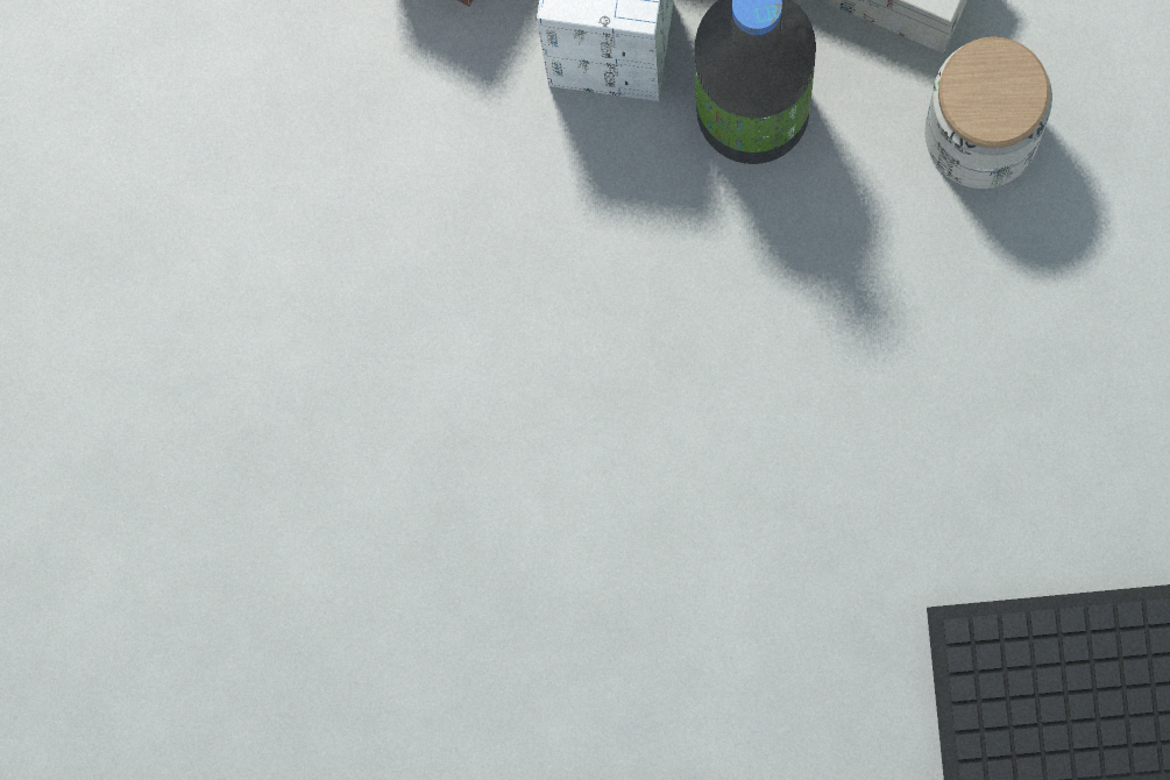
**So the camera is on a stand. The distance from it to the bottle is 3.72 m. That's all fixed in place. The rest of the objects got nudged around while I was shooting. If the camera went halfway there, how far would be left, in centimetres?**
186

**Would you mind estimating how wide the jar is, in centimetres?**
10

